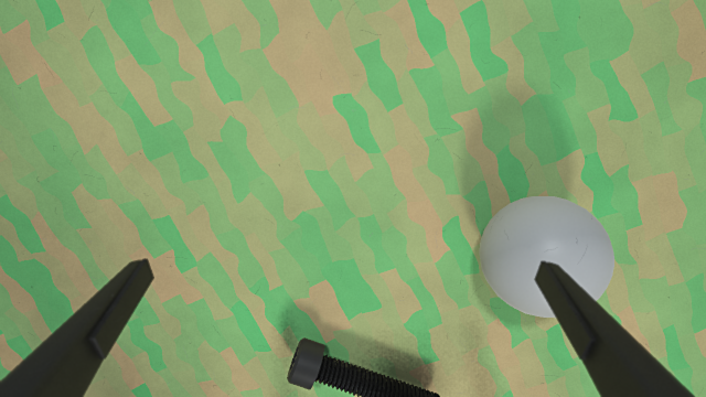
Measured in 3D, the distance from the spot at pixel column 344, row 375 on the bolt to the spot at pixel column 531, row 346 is 11.1 centimetres.
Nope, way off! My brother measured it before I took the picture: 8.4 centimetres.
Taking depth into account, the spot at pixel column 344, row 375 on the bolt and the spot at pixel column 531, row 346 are 8.4 centimetres apart.
